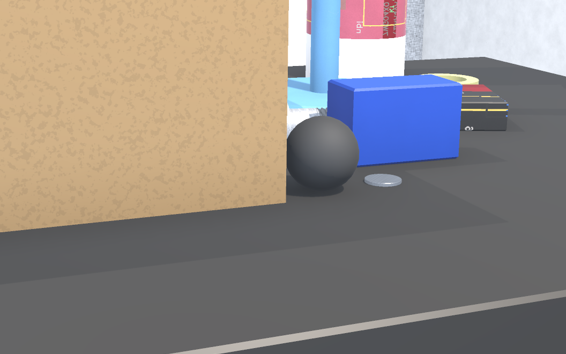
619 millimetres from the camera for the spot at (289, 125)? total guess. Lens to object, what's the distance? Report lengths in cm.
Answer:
approximately 60.7cm
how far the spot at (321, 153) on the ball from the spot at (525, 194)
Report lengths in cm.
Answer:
approximately 11.3cm
